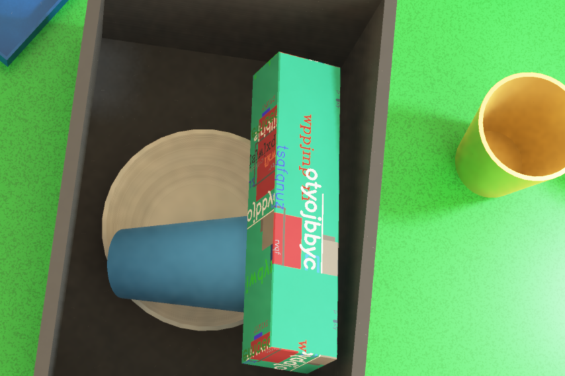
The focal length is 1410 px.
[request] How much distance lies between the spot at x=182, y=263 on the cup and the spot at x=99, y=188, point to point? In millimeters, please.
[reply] Somewhere around 135 mm.
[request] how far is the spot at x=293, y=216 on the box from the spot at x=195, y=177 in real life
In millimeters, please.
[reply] 178 mm or so.
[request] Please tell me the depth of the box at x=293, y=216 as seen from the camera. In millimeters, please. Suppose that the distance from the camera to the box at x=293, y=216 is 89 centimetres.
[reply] Depth: 890 mm.
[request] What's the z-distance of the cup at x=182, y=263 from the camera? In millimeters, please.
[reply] It's 940 mm away.
